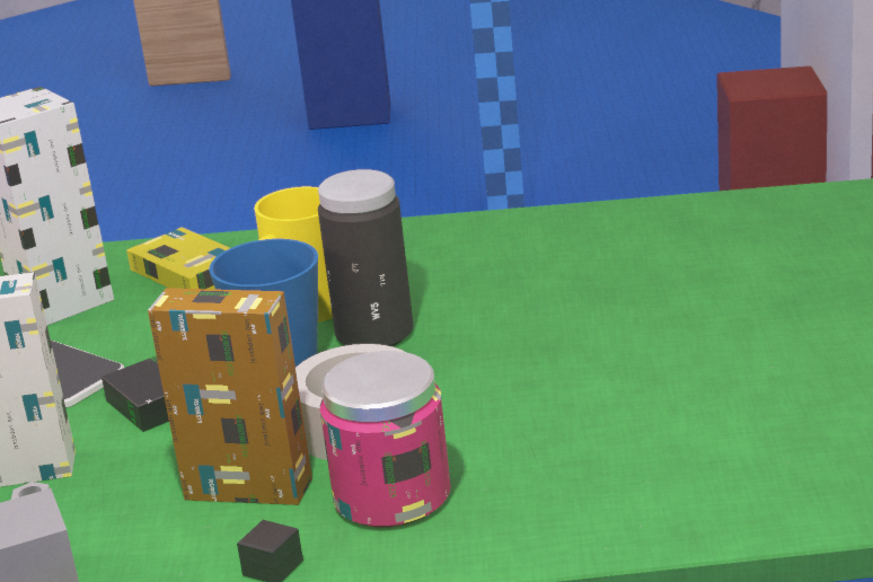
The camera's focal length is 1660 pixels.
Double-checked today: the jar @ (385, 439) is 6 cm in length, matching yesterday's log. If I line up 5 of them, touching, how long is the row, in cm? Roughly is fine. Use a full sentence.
That would be 30 cm.
